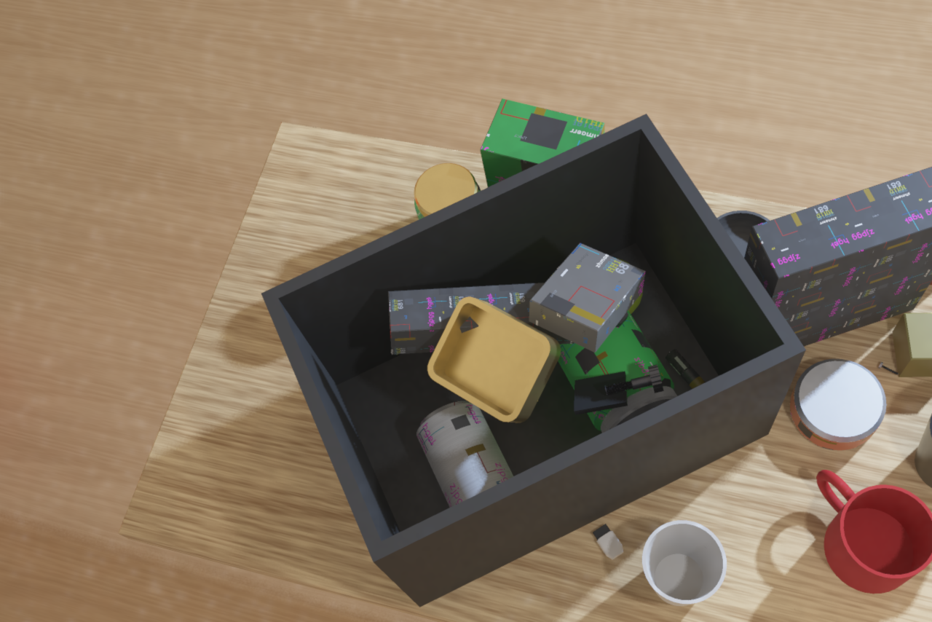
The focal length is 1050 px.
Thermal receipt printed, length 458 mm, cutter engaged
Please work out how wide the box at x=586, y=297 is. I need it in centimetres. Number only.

7.2

